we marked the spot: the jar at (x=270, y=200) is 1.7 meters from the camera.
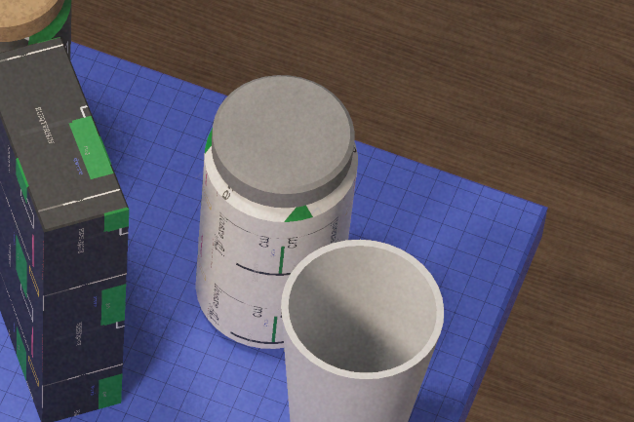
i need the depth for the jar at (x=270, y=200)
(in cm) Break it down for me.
Distance = 170.0 cm (from the question)
There's nothing to calculate: the depth is 170.0 cm.
